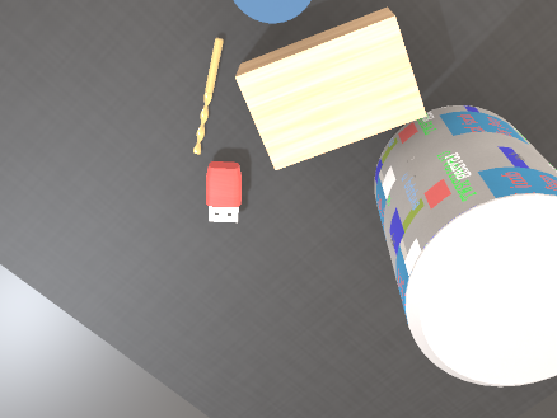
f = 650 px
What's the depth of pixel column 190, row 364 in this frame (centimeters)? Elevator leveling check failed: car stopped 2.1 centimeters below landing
35.8
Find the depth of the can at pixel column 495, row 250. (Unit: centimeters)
20
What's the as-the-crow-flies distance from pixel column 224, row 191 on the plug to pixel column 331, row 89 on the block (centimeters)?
7.2
